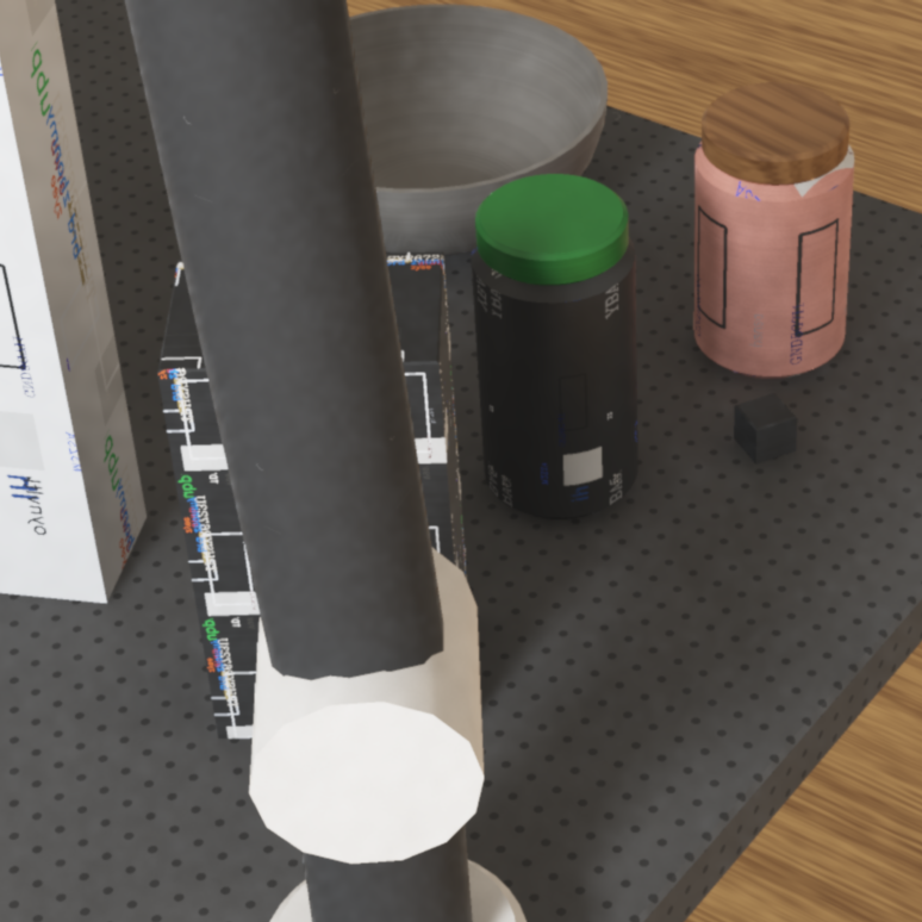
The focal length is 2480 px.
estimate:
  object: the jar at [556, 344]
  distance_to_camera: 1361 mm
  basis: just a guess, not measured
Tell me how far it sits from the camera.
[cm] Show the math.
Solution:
Physical span ≈ 6.4 cm
Edge pixels: (476, 351), (636, 341)
Apparent span = √((636 - 476)² + (351 - 341)²) = 160 px
Distance from the camera = focal length · physical span / apparent span = 2480 · 6.4 / 160 = 99.2 cm
